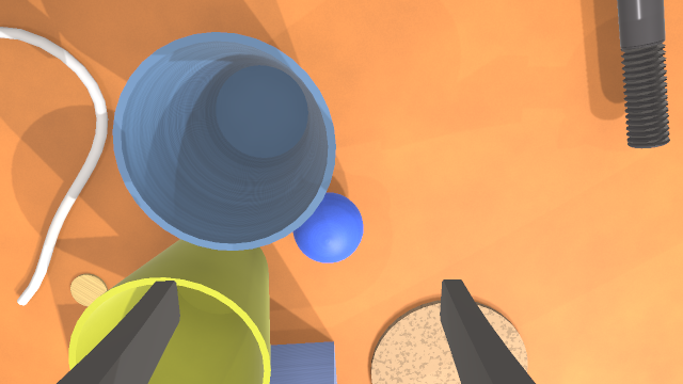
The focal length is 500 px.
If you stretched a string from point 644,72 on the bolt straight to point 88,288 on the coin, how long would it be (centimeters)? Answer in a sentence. I get 33.6 cm.
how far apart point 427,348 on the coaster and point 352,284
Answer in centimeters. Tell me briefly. roughly 6.6 cm
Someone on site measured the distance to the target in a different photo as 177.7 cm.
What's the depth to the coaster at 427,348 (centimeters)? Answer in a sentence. I'd estimate 32.1 cm.
